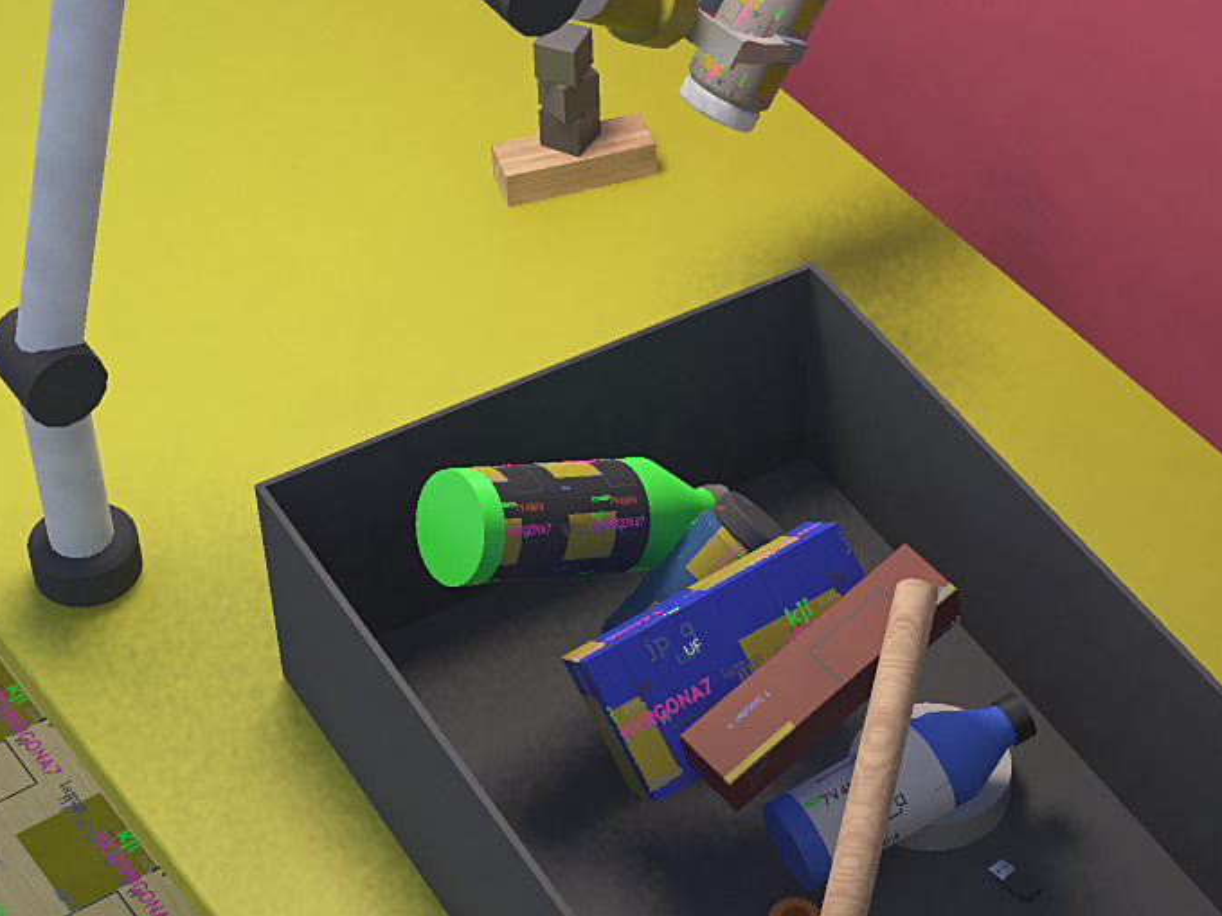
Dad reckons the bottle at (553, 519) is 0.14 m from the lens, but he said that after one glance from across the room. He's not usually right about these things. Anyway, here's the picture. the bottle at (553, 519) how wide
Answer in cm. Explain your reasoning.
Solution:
Depth ≈ 202.2 cm
Endpoints: (569, 462), (576, 574)
Size in pixels = √((576 - 569)² + (574 - 462)²) = 112 px
Focal length ≈ 3380 px
True size = depth × size in pixels / focal length = 202.2 × 112 / 3380 = 6.7 cm
